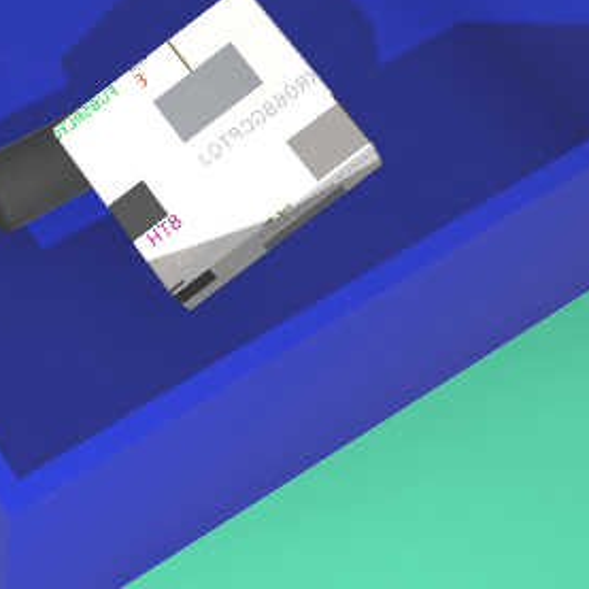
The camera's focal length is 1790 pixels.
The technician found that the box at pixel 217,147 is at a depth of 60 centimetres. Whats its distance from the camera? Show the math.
Distance = 60.0 cm (your figure)
There's nothing to calculate: the depth is 60.0 cm.
